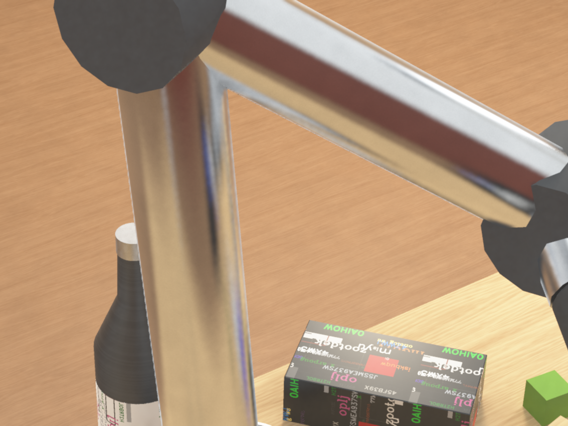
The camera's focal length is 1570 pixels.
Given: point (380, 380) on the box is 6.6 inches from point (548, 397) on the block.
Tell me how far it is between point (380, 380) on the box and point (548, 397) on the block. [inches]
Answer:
6.6
